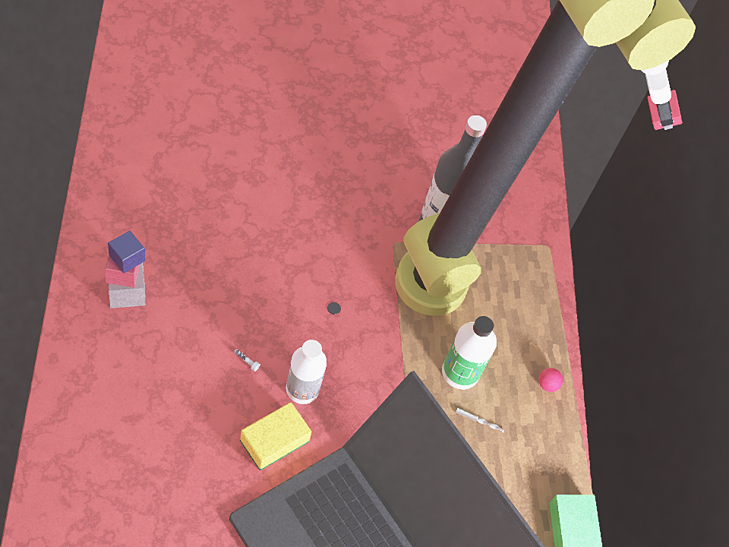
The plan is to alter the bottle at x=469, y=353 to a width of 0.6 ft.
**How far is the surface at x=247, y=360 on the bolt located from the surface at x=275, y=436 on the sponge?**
0.5 ft

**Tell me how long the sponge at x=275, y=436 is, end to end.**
0.3 ft

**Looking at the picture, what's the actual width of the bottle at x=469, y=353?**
0.2 ft

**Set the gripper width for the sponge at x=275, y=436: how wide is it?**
0.2 ft

